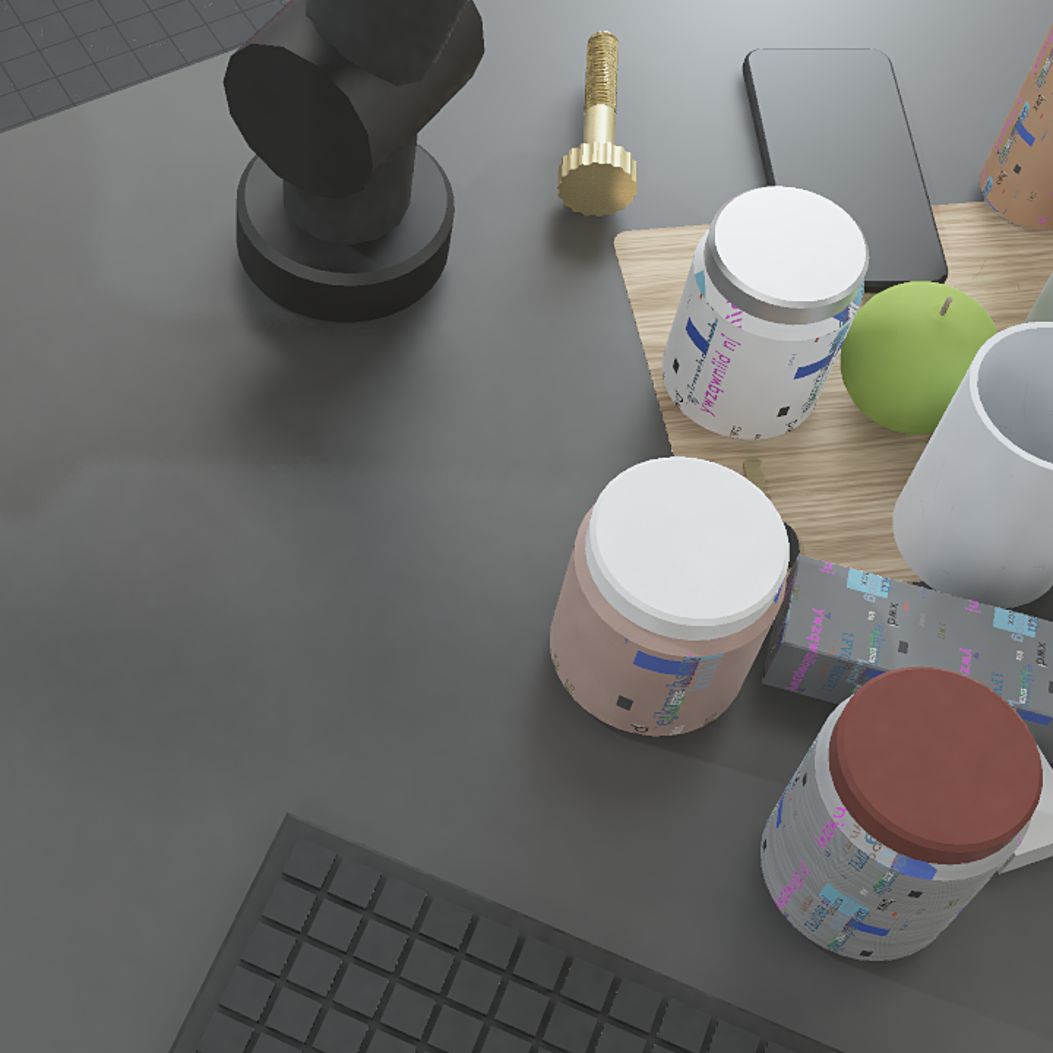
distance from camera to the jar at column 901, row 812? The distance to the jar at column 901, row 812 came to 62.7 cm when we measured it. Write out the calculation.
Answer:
Distance from the camera = 62.7 cm (your figure)
Answer: 62.7 cm
